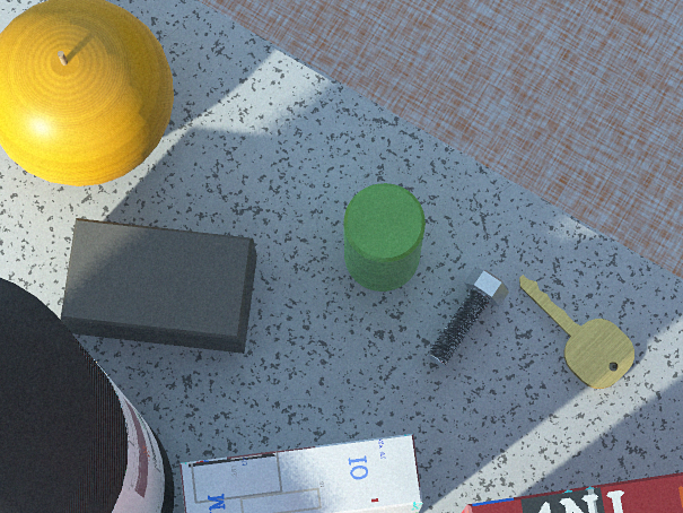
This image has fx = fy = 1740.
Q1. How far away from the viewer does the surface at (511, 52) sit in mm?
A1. 1593mm

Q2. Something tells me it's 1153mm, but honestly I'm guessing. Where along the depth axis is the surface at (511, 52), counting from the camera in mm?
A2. 1593mm

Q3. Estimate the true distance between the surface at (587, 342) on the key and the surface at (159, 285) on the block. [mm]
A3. 180mm

